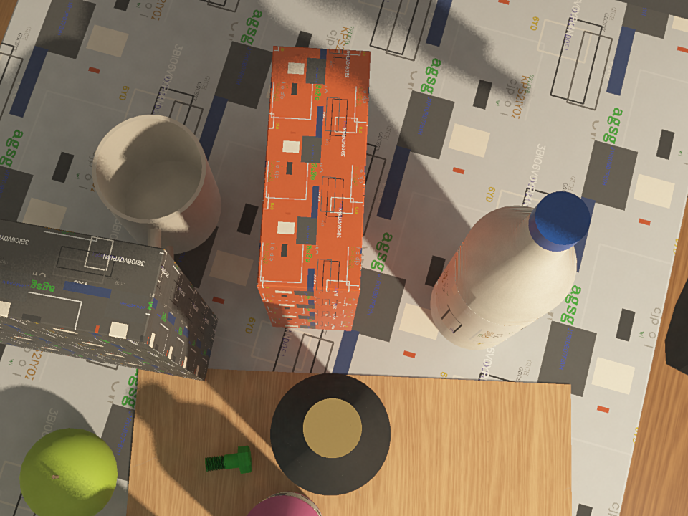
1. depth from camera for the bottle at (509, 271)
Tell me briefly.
Maybe 57.9 cm.
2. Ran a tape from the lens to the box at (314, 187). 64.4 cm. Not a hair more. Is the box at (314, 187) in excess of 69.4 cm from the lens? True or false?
False.
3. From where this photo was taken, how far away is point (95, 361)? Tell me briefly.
82 cm.
